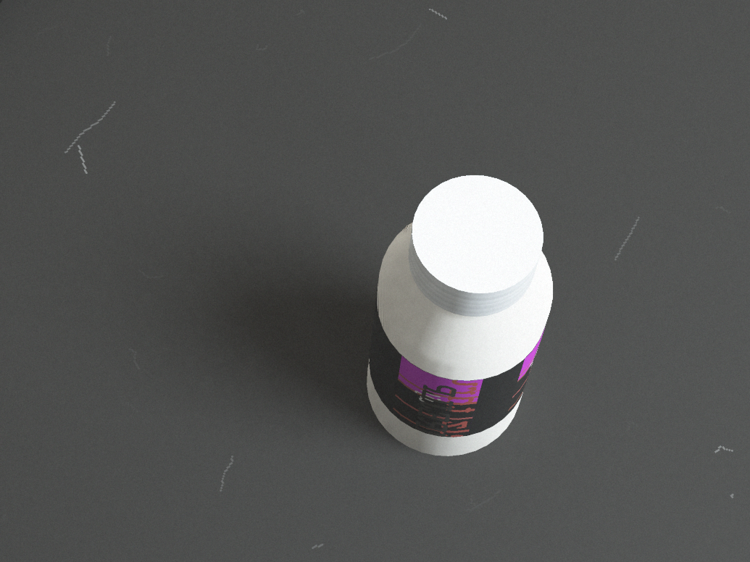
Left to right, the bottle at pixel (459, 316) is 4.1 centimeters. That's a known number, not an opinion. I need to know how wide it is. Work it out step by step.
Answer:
Physical size = 4.1 cm (given)
Answer: 4.1 cm
